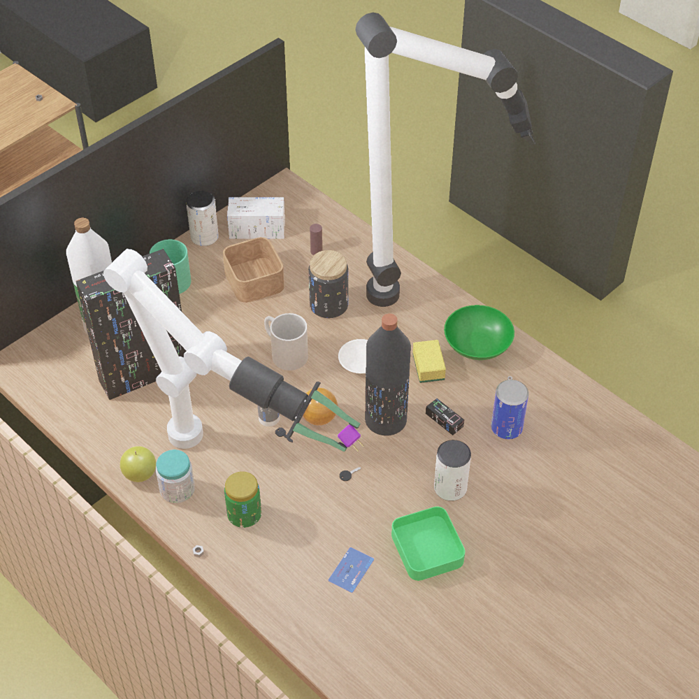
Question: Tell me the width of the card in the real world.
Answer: 0.05 m

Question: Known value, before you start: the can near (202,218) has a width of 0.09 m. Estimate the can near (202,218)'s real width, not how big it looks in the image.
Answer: 0.09 m

